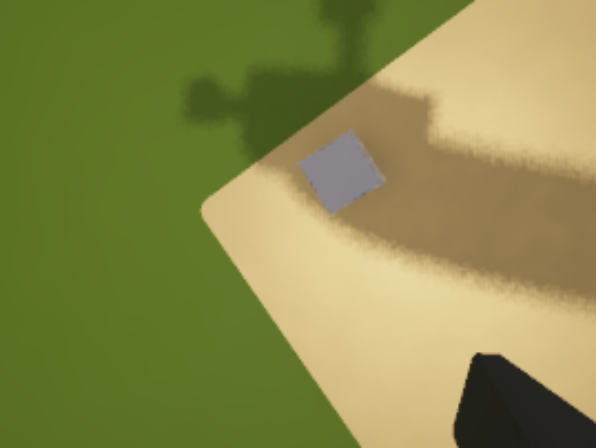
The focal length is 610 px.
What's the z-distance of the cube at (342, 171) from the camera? I'd say 377 millimeters.
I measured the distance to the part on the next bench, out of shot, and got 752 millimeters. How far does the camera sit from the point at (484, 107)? 395 millimeters or so.
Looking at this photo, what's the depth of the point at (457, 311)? About 418 millimeters.
